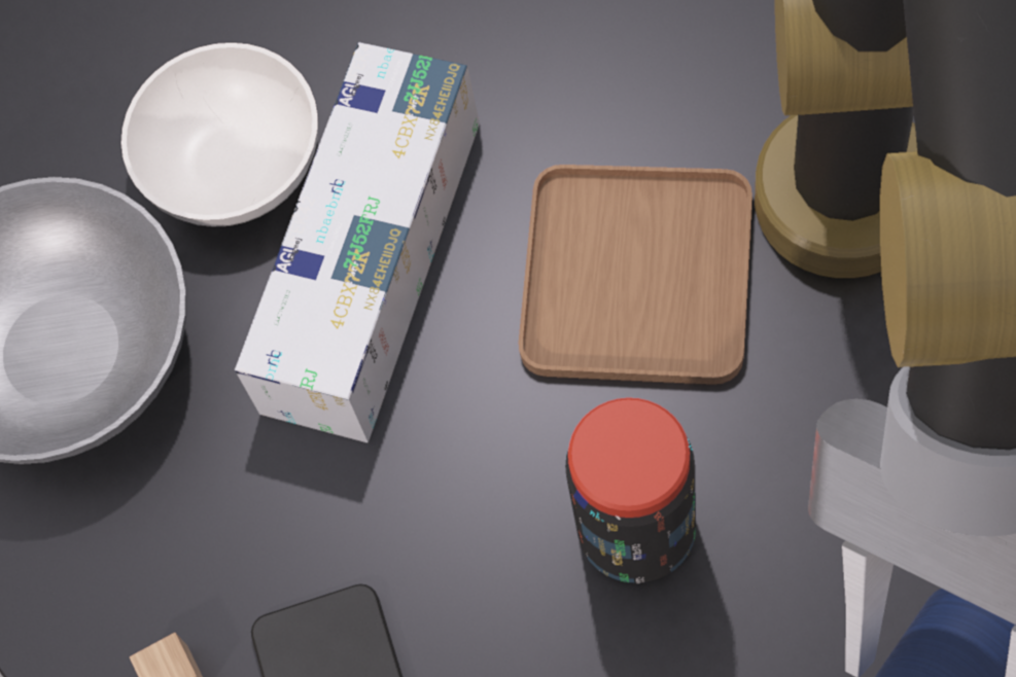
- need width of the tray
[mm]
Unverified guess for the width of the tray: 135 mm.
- approximately 129mm
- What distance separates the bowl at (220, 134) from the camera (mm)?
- approximately 1268mm
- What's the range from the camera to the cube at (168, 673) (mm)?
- approximately 1115mm
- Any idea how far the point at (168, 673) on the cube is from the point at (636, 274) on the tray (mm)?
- approximately 359mm
